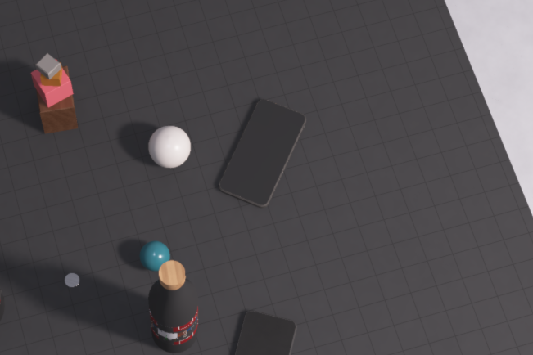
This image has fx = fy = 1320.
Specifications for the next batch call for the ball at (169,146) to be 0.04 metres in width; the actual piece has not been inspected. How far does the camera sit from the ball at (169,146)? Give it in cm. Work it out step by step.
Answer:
Actual span ≈ 5.6 cm
Edge pixels: (148, 146), (190, 146)
Span in pixels = 190 − 148 = 42 px
Distance from the camera = focal length × actual span ÷ span in pixels = 1320 × 5.6 ÷ 42 = 176.0 cm
